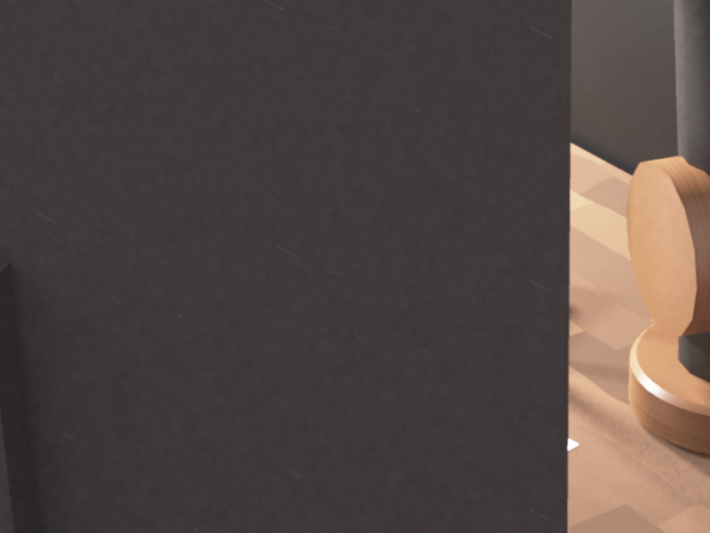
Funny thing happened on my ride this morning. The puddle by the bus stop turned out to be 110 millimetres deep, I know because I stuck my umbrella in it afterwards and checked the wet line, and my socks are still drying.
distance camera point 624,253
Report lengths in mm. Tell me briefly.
Along the camera's viewing axis, point 624,253 is 1759 millimetres out.
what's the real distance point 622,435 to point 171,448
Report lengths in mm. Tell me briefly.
The segment joining point 622,435 and point 171,448 has a length of 435 millimetres.
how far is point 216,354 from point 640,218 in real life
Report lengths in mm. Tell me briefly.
The 3D distance between point 640,218 and point 216,354 comes to 446 millimetres.
